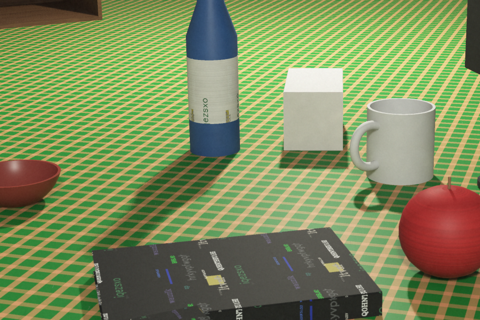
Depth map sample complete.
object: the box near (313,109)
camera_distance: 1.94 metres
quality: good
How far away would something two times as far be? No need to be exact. 3.88 metres.
